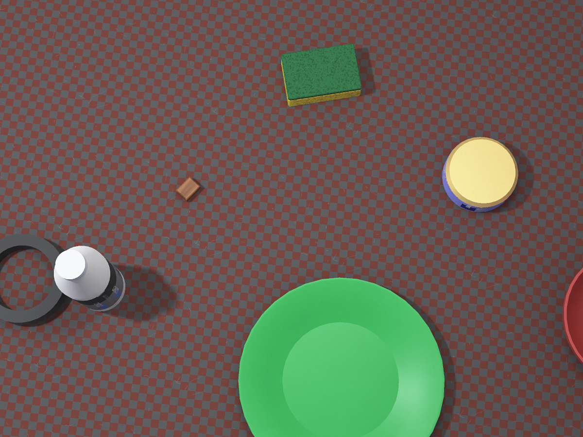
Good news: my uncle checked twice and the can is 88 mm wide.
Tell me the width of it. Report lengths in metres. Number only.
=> 0.088
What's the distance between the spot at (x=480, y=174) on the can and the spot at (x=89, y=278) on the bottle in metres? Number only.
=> 0.461
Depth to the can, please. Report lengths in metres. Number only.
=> 1.172
